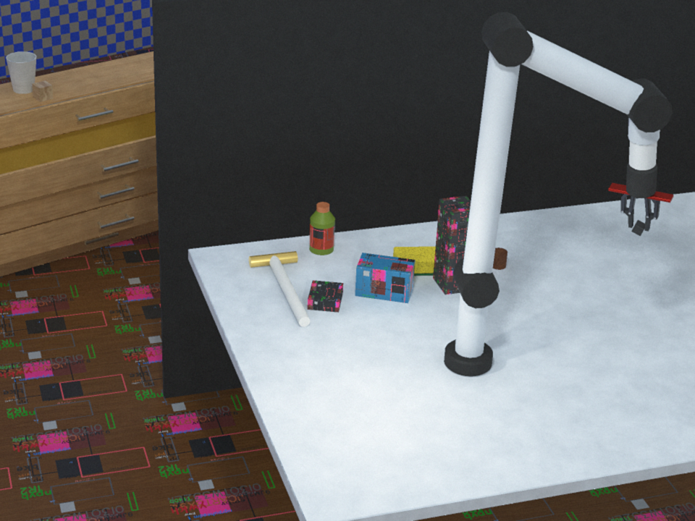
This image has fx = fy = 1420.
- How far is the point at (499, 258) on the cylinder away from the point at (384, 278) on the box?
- The distance is about 31 centimetres.
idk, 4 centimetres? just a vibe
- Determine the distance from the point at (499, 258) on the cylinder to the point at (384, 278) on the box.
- ~31 centimetres
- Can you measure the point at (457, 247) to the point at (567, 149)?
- I'd say 89 centimetres.
